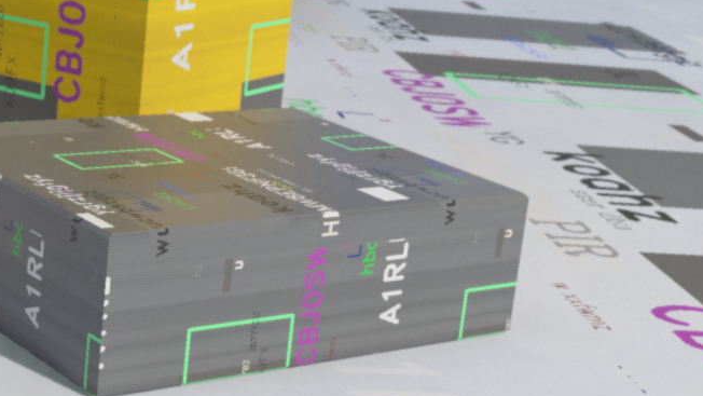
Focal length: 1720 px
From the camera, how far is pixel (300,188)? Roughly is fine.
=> 0.29 m
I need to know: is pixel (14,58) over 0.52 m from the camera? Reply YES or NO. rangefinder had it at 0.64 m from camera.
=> YES
